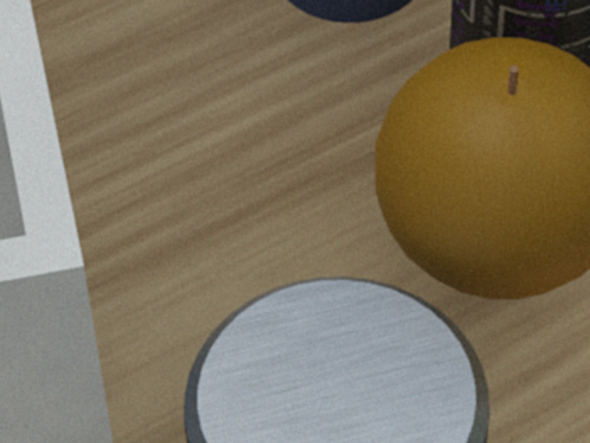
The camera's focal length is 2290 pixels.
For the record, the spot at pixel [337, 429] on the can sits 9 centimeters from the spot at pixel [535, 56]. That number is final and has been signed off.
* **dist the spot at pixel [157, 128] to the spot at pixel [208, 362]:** 9 centimeters.
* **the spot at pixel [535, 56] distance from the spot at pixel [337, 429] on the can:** 9 centimeters.
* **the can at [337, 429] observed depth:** 46 centimeters.
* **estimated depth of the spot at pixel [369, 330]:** 47 centimeters.
